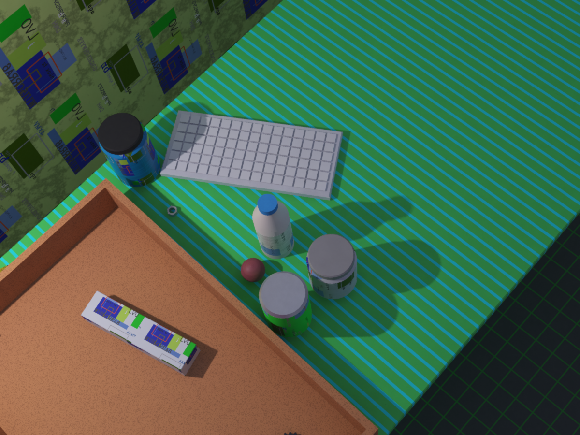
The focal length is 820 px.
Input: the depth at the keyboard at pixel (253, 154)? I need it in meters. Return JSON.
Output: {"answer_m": 1.43}
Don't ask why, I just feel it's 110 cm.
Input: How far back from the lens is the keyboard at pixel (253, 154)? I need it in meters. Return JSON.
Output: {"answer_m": 1.43}
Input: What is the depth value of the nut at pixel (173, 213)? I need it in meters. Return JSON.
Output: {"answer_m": 1.41}
